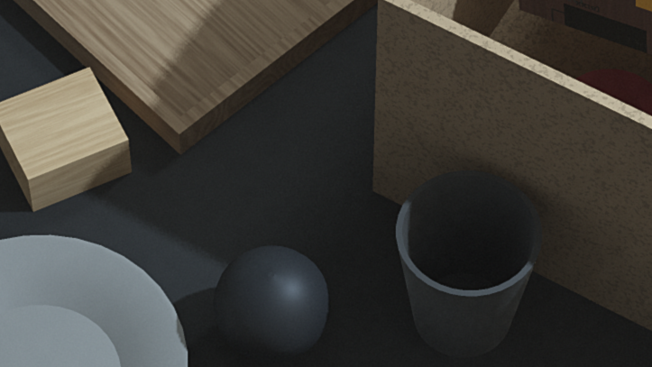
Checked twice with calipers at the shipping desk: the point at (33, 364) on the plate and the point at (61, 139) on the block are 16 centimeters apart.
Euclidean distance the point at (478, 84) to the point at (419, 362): 22 centimeters
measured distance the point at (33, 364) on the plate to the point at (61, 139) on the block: 16 centimeters
